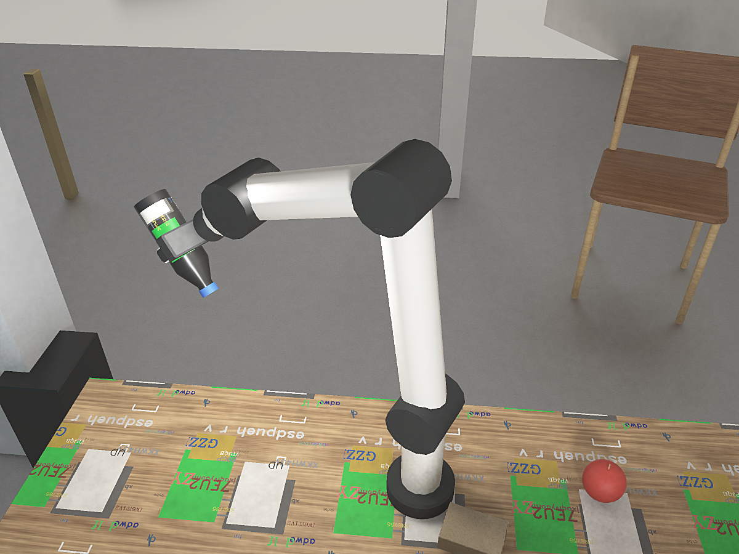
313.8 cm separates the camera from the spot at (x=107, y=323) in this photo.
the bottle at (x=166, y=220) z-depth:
134.8 cm
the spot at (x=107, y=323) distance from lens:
313.8 cm
